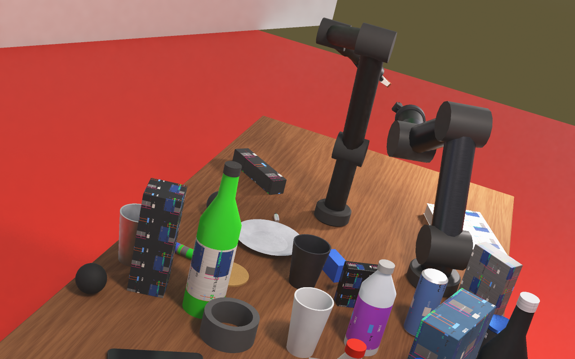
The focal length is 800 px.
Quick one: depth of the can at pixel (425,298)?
I'd say 155 cm.

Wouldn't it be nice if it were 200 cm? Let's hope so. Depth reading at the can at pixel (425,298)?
I'd say 155 cm.

